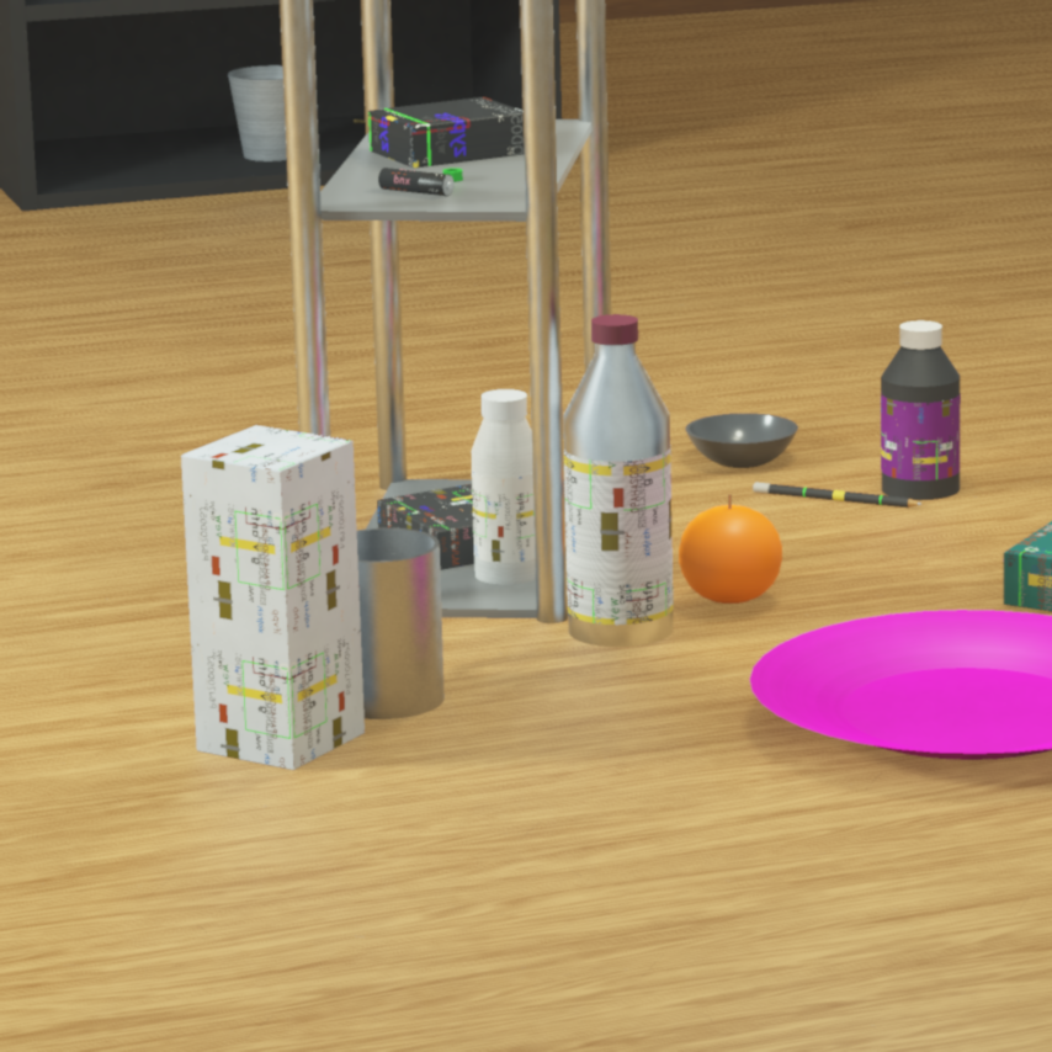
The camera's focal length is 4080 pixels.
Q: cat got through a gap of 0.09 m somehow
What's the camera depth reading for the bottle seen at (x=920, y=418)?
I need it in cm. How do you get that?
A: Real span ≈ 12.8 cm
Opposite edges: (920, 322), (920, 499)
Span in pixels = 499 - 322 = 177 px
Depth = focal length · real span / span in pixels = 4080 · 12.8 / 177 = 295.1 cm
